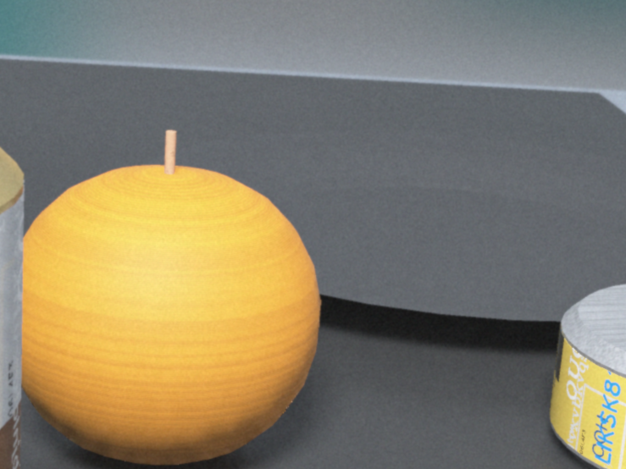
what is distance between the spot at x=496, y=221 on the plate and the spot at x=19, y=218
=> roughly 0.404m
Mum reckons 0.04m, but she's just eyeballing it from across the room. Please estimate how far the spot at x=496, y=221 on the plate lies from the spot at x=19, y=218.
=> My estimate is 0.404m.
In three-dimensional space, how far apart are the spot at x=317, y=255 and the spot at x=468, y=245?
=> ~0.062m
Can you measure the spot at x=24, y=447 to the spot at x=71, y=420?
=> They're about 0.033m apart.
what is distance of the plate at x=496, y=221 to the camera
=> I'd estimate 0.595m.
